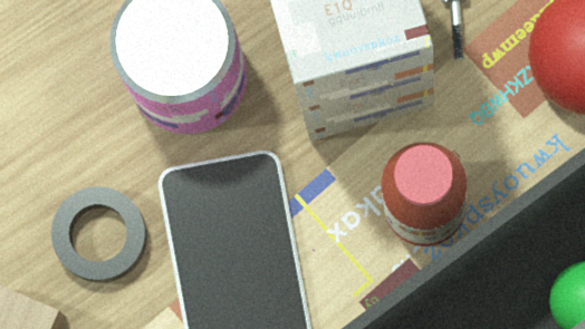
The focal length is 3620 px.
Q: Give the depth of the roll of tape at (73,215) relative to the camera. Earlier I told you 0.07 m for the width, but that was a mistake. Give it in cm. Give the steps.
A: Physical span ≈ 5.3 cm
Endpoints: (65, 200), (133, 268)
Span in the image = √((133 - 65)² + (268 - 200)²) = 96 px
Depth = focal length · physical span / span in the image = 3620 · 5.3 / 96 = 199.9 cm
